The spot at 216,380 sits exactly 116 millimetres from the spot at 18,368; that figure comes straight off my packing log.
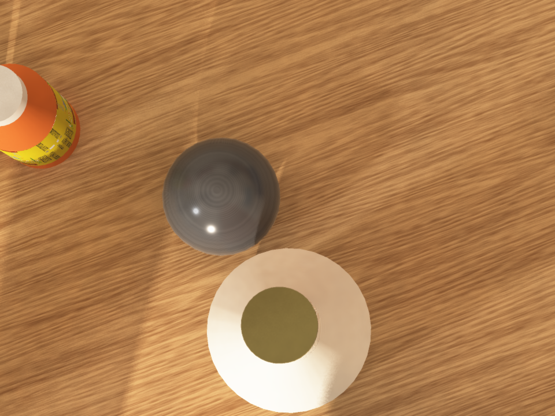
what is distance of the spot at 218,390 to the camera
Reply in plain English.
The camera is 908 millimetres from the spot at 218,390.
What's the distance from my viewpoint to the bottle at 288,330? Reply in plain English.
It's 610 millimetres away.
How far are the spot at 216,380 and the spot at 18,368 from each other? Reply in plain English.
116 millimetres, going by the figure you gave.
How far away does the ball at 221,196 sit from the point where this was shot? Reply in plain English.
That's 852 millimetres.
